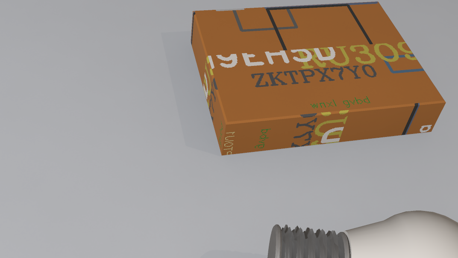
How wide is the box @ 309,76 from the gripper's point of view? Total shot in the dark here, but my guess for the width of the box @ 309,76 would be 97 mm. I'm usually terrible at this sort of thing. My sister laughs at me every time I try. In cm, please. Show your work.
Depth ≈ 29.7 cm
Endpoints: (202, 83), (416, 59)
Span in the image = √((416 − 202)² + (83 − 59)²) = 215 px
Focal length ≈ 580 px
Actual span = depth × span in the image / focal length = 29.7 × 215 / 580 = 11.0 cm
